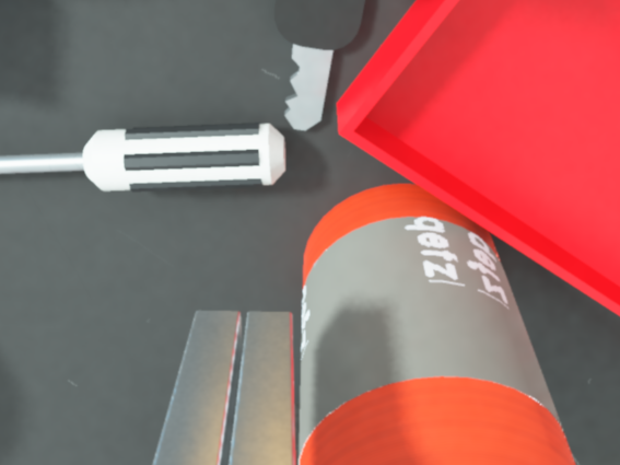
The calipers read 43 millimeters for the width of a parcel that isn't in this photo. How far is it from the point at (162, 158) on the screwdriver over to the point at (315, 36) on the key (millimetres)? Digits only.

42

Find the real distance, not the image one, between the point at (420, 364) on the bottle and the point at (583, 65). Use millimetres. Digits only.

77

